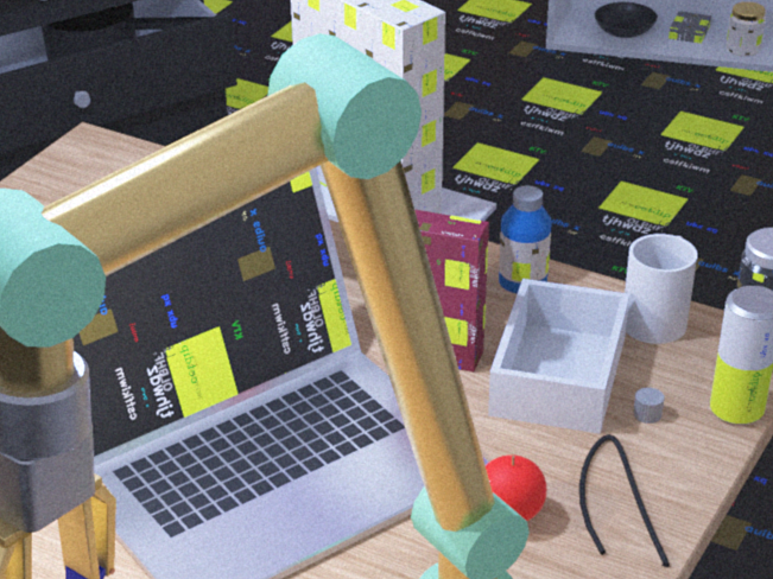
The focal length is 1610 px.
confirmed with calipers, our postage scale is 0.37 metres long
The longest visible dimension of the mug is 0.11 metres.
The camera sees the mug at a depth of 1.63 metres.
